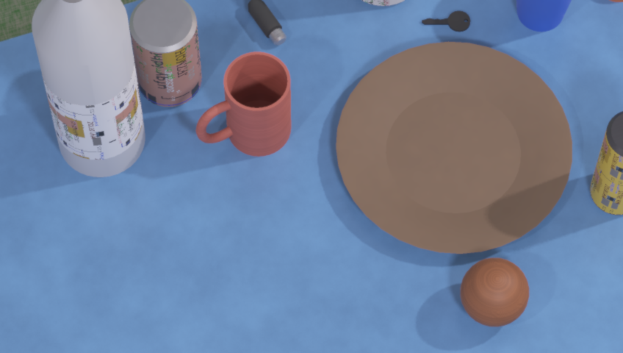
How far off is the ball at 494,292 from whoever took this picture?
It's about 1.99 m away.

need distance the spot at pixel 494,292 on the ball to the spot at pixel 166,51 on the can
Looks like 0.39 m.

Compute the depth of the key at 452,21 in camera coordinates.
Approximately 2.19 m.

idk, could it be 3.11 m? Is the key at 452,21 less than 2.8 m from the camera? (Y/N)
Y

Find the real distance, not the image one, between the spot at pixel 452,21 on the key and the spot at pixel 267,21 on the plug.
It comes to 0.19 m.

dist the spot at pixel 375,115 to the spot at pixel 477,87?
It's about 0.11 m.

